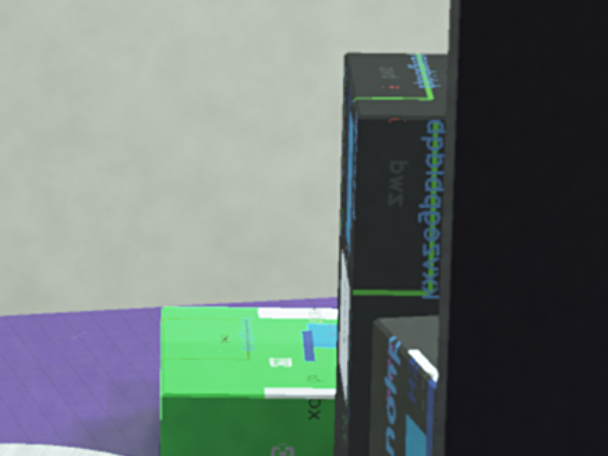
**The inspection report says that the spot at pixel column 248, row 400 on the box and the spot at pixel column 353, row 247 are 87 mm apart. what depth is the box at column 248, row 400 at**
810 mm.

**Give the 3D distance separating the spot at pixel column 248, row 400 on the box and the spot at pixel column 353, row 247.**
87 mm.

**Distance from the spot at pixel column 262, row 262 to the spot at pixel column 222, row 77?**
156 mm.

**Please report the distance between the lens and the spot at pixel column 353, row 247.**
731 mm.

